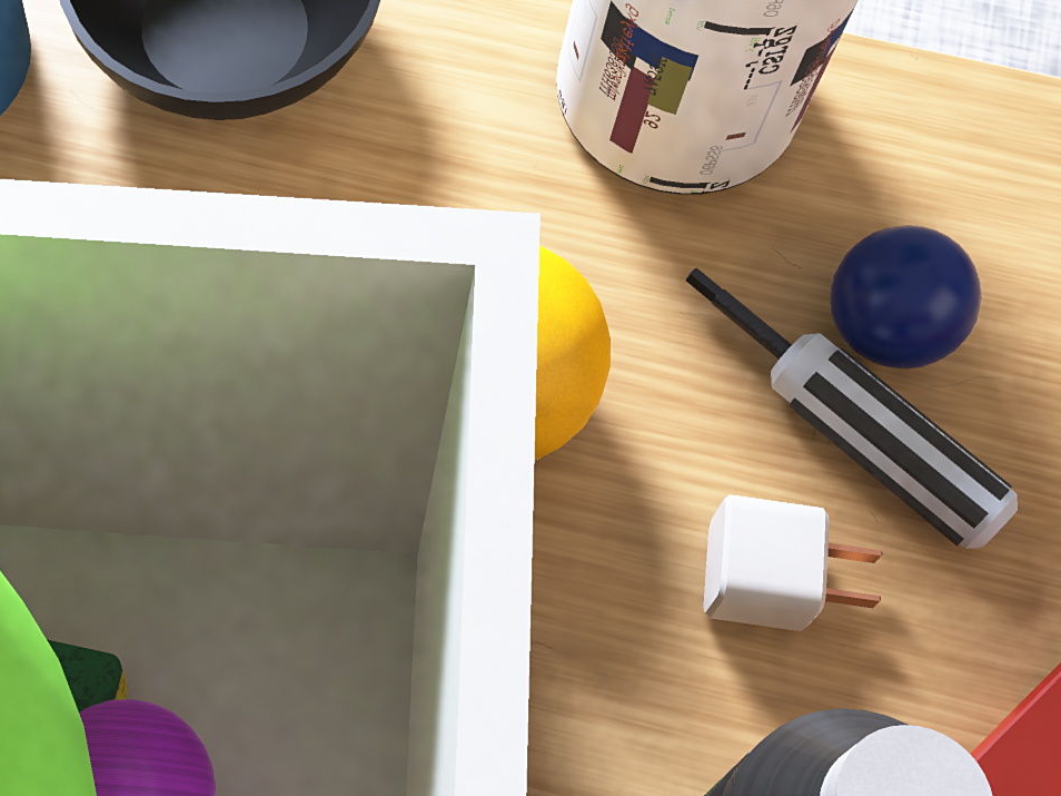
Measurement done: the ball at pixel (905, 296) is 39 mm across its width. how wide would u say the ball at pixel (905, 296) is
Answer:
39 mm
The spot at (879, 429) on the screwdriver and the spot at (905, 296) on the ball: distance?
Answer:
36 mm
